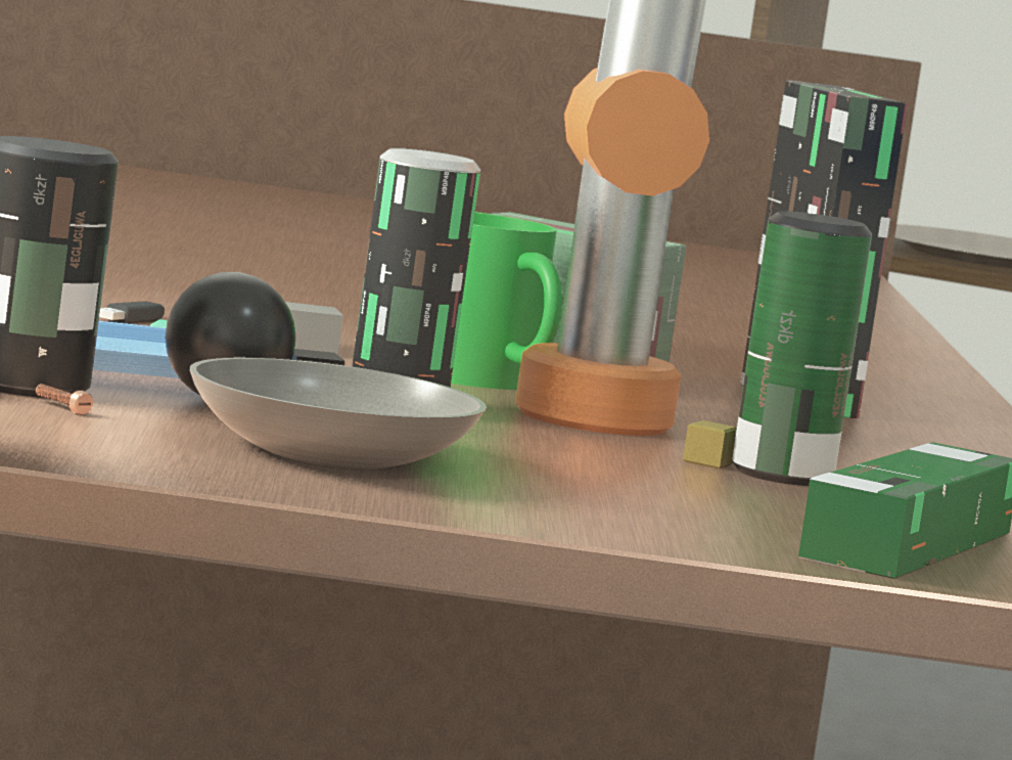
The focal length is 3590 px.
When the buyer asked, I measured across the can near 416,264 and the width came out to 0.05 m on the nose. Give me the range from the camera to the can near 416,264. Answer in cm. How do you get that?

Physical span ≈ 5.0 cm (your figure)
Opposite edges: (366, 259), (465, 272)
Apparent span = √((465 − 366)² + (272 − 259)²) = 100 px
Depth = focal length × physical span ÷ apparent span = 3590 × 5.0 ÷ 100 = 179.5 cm
